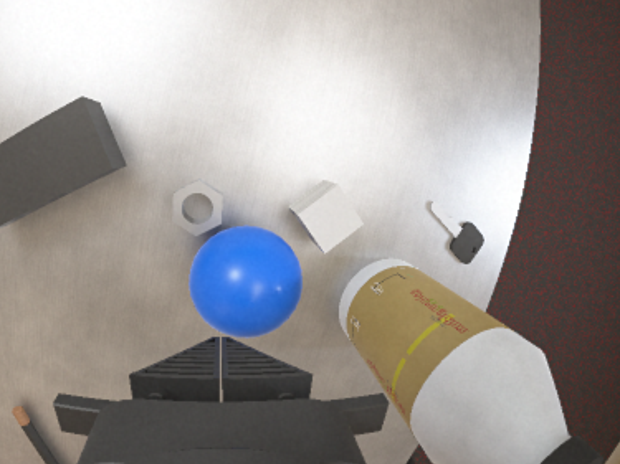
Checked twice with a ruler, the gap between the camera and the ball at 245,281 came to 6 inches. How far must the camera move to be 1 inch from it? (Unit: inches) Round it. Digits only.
5

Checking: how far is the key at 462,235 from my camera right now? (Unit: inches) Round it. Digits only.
9

